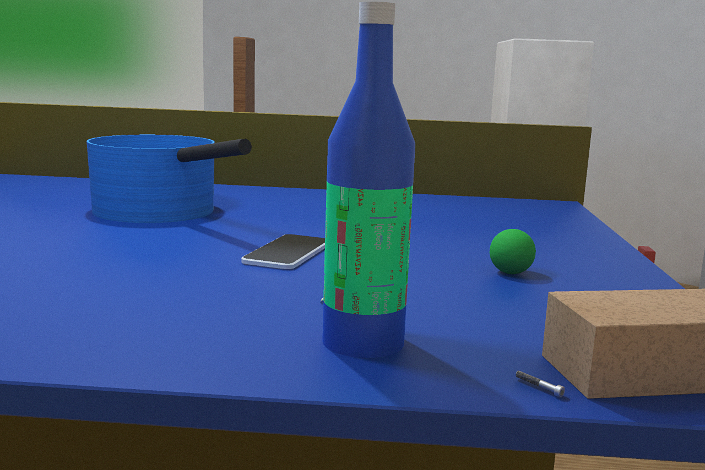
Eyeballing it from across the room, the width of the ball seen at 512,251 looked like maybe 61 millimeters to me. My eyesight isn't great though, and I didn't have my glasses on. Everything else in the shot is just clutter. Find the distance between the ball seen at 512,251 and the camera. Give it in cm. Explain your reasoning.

Physical size ≈ 5.5 cm
Endpoints: (489, 251), (535, 251)
Size in the image = 535 − 489 = 46 px
Focal length ≈ 730 px
Depth = focal length × physical size / size in the image = 730 × 5.5 / 46 = 87.3 cm
